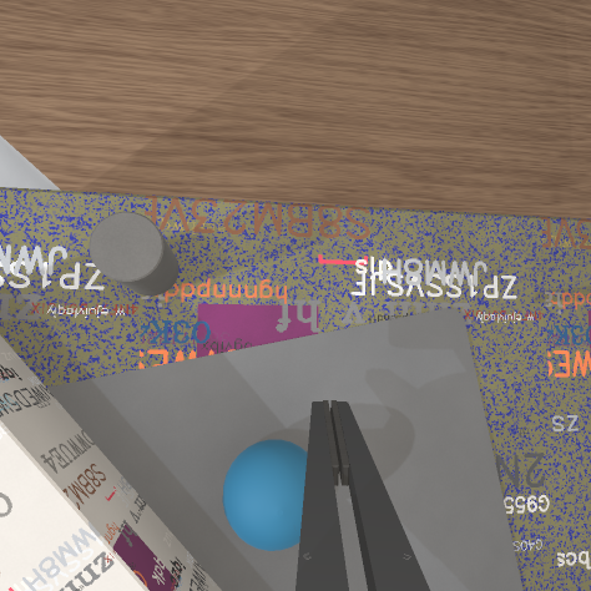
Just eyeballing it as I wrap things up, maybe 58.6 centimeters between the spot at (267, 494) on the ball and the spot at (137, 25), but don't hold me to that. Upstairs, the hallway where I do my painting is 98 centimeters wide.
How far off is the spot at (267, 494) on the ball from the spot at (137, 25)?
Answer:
121.4 centimeters.
